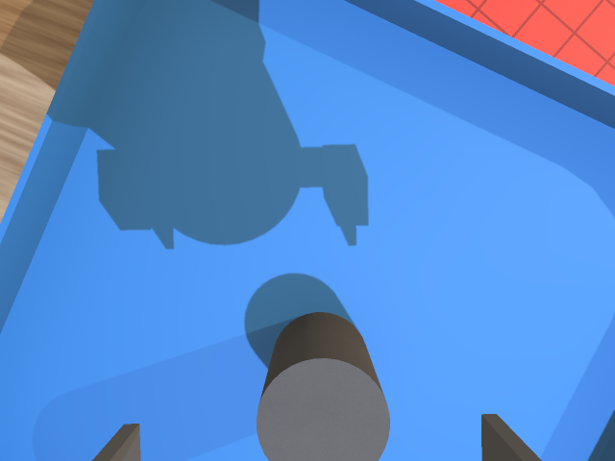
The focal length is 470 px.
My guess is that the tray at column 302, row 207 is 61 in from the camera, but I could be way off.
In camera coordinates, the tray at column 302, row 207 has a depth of 9 in.
